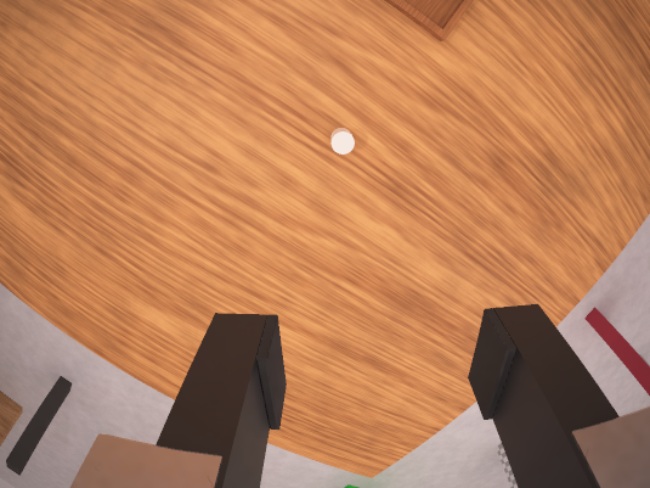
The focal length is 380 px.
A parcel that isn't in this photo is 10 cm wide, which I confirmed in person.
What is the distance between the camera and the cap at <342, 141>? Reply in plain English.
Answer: About 32.1 cm.
